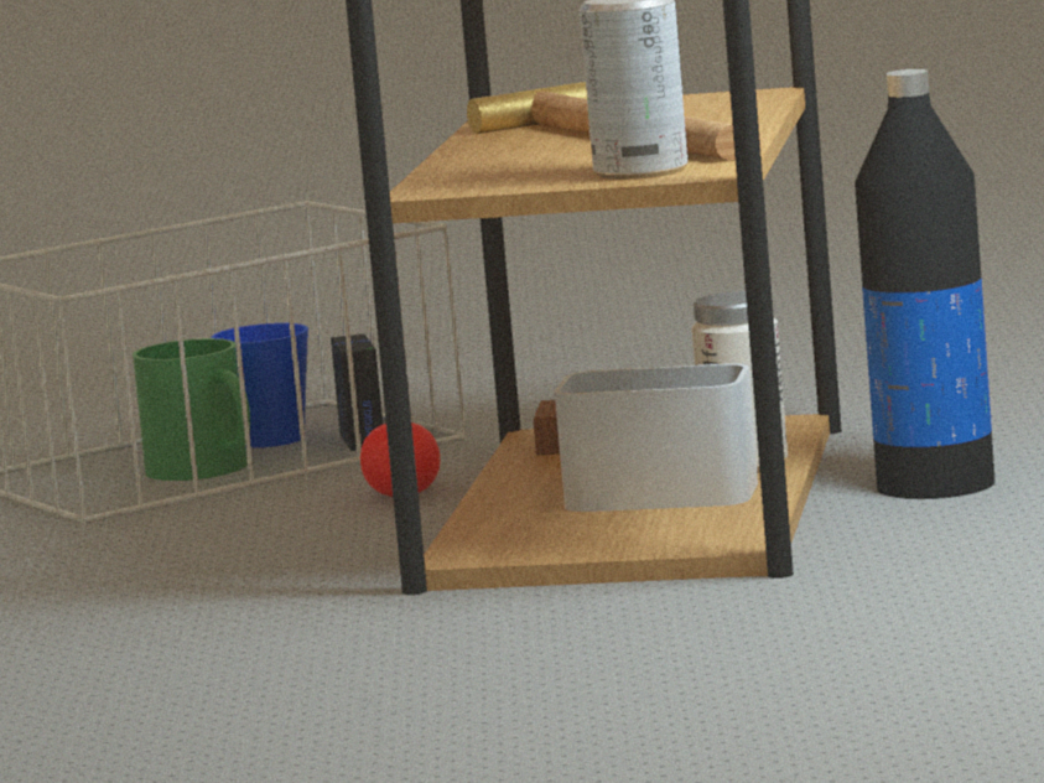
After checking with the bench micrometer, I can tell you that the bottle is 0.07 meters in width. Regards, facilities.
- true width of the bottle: 0.07 meters
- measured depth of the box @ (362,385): 2.72 meters
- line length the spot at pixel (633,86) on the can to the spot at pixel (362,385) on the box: 0.5 meters
